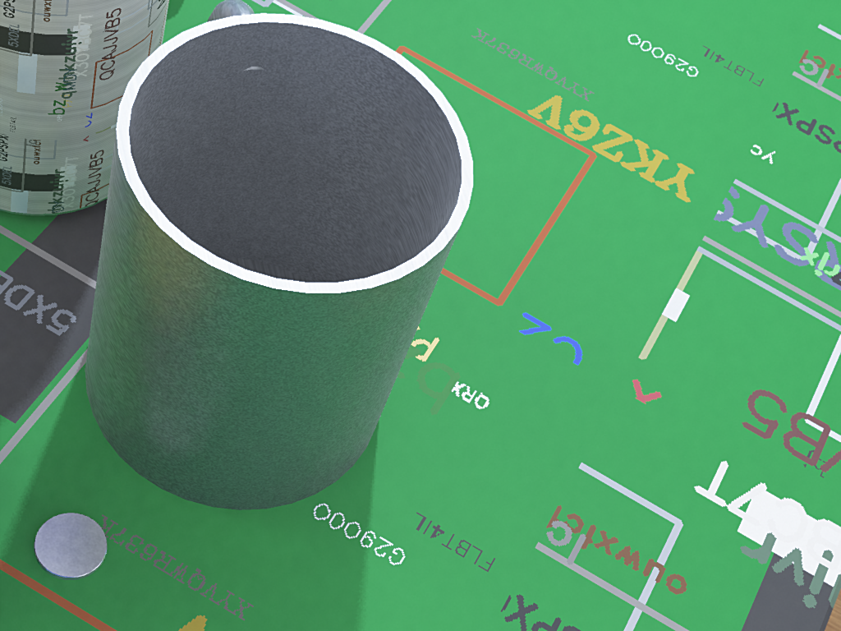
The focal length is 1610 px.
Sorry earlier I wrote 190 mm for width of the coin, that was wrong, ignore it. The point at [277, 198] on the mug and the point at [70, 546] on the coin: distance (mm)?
122
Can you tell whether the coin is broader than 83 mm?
no
